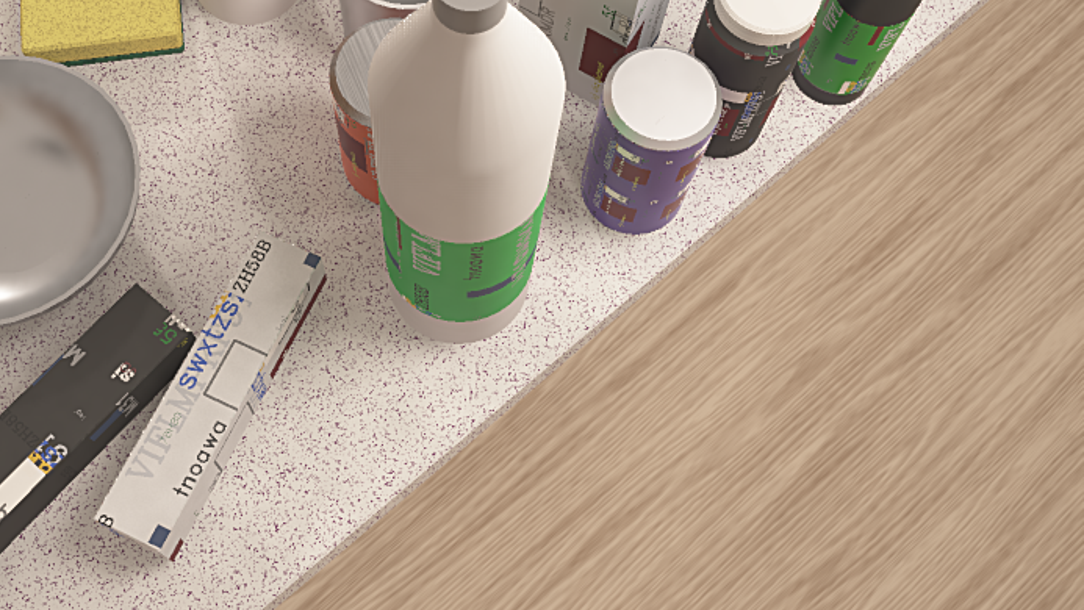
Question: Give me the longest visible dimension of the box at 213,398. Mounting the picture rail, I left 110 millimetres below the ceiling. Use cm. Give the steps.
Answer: Depth ≈ 68.4 cm
Edges: (132, 541), (293, 246)
Span in pixels = √((293 − 132)² + (541 − 246)²) = 336 px
Focal length ≈ 1210 px
True span = depth × span in pixels ÷ focal length = 68.4 × 336 ÷ 1210 = 19.0 cm
